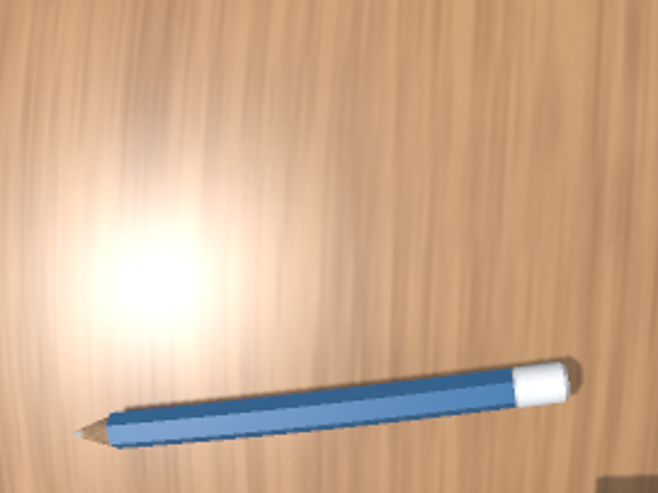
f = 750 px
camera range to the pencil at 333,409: 16 cm
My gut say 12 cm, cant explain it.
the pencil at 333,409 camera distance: 16 cm
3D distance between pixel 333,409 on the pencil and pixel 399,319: 2.5 cm
